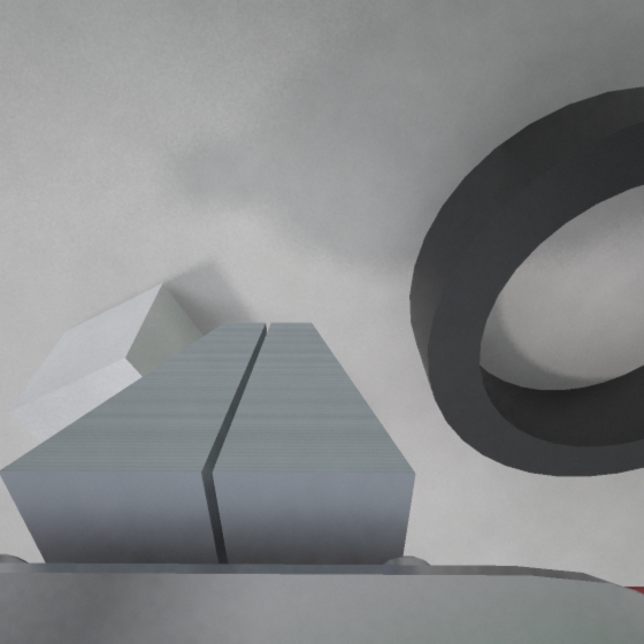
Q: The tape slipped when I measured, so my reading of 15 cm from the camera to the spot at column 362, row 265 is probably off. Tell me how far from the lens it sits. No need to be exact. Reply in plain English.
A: Looks like 13 cm.
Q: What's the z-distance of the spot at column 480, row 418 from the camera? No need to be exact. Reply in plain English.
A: 13 cm.
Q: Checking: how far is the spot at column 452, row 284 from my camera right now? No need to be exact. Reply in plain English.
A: Close to 11 cm.
